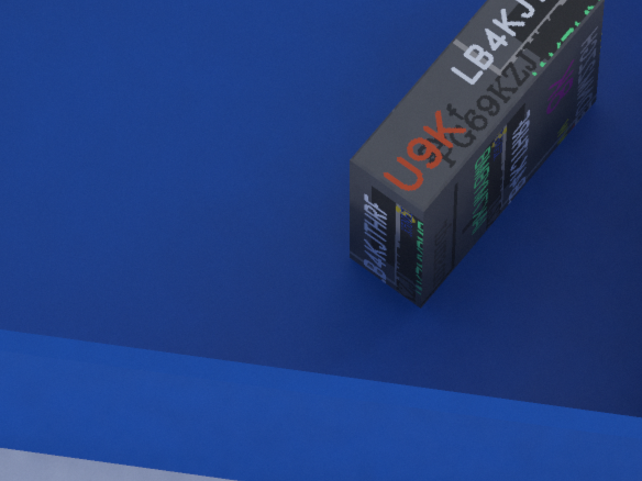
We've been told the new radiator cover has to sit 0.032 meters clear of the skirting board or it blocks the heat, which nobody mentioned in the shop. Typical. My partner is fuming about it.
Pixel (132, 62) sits 1.98 meters from the camera.
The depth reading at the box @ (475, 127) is 1.89 meters.
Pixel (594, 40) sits 1.93 meters from the camera.
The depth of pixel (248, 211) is 1.96 meters.
